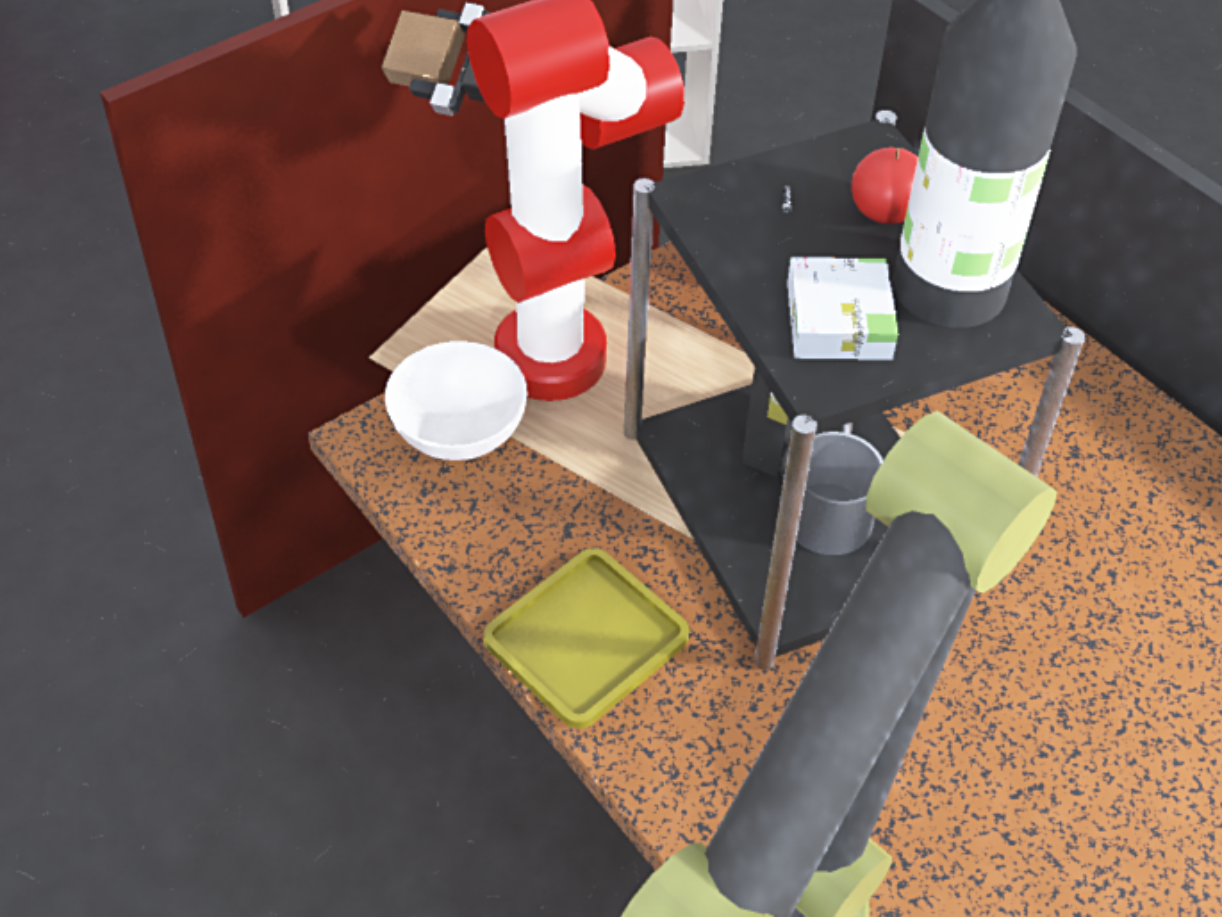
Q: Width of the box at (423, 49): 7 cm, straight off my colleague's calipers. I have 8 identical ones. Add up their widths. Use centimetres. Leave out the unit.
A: 56
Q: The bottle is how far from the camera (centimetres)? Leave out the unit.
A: 111
